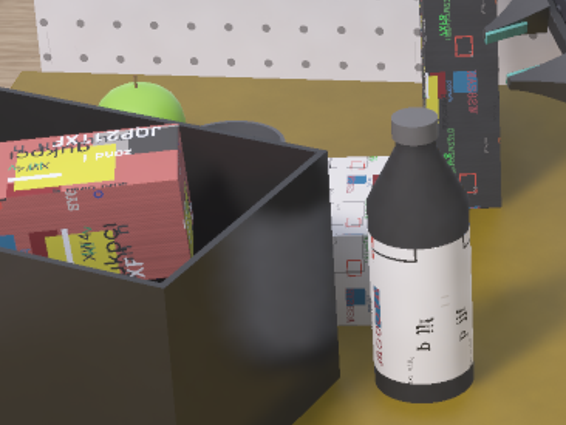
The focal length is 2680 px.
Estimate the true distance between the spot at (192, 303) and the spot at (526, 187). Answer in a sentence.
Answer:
As the crow flies, the spot at (192, 303) to the spot at (526, 187) is 0.5 m.
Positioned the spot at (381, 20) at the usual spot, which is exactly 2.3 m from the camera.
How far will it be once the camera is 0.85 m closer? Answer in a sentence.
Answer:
That comes to 1.45 m.
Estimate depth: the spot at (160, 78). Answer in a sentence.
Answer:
The camera depth at the spot at (160, 78) is 2.26 m.
